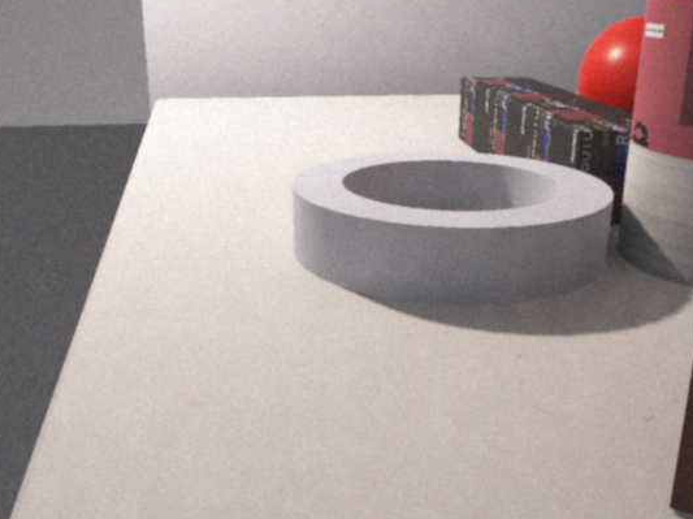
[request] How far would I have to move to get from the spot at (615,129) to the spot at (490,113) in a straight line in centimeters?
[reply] 12.1 centimeters
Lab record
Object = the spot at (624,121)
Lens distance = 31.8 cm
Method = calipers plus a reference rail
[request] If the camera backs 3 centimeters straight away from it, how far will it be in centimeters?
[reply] 34.8 centimeters
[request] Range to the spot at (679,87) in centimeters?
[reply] 23.4 centimeters
